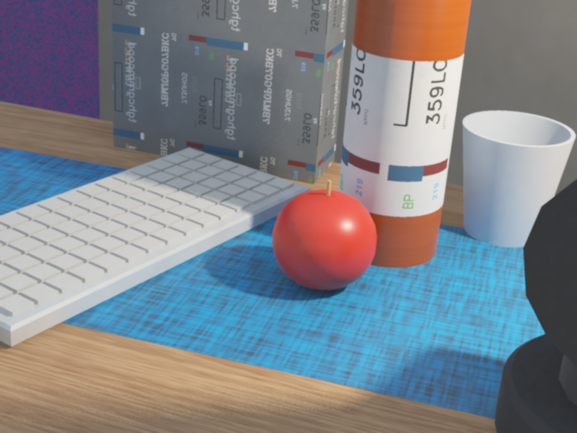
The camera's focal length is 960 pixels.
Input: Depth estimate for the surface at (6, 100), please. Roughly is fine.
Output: 3.02 metres
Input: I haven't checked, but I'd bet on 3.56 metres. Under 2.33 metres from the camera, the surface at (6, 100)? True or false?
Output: False
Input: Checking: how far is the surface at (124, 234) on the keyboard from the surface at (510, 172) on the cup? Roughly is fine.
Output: 0.28 metres
